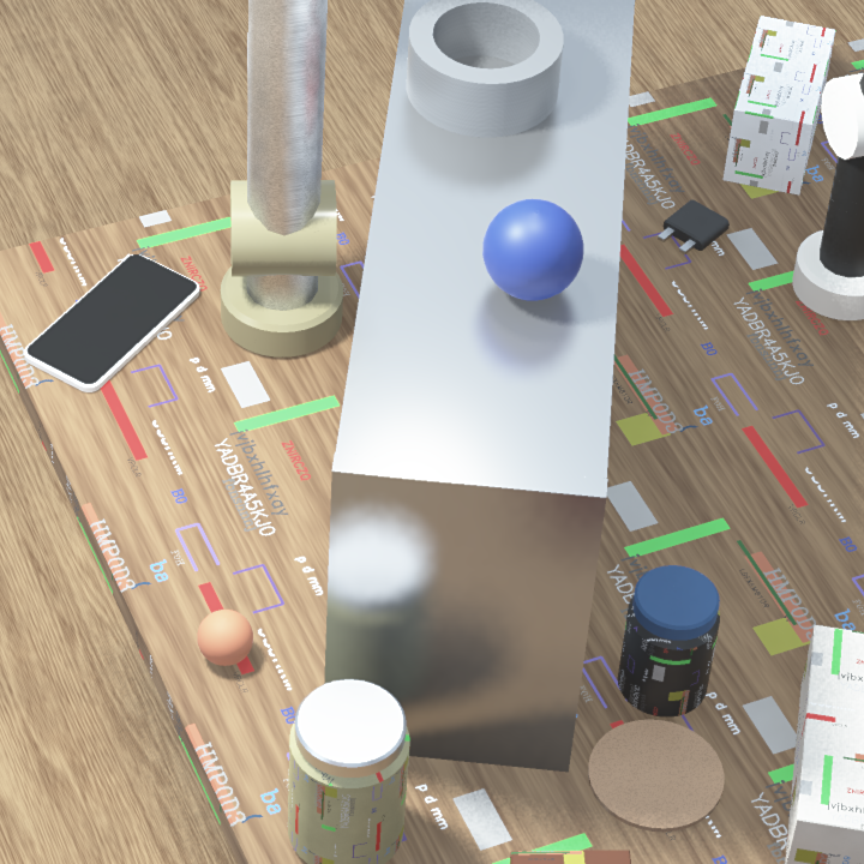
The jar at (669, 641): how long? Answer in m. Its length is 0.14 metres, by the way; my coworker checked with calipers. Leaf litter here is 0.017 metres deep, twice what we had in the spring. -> 0.14
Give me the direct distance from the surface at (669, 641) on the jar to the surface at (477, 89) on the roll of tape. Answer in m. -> 0.52
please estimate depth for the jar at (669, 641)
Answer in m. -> 2.47
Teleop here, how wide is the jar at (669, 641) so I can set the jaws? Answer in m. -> 0.08
